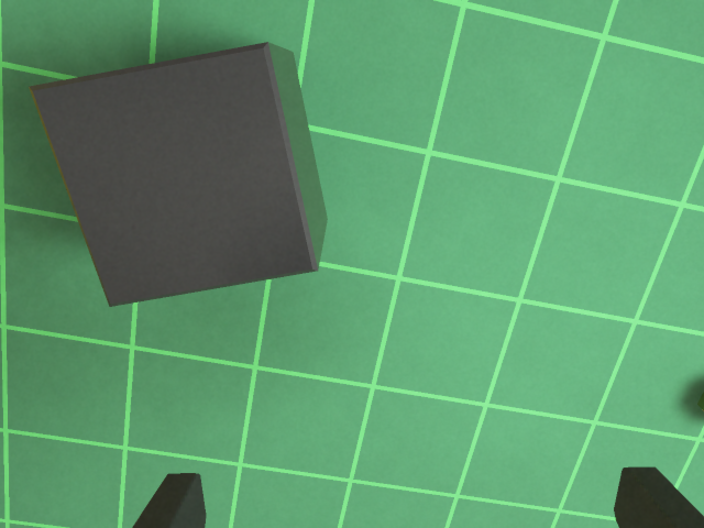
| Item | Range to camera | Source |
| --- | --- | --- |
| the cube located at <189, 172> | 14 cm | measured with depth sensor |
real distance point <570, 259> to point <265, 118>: 14 cm.
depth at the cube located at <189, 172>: 14 cm.
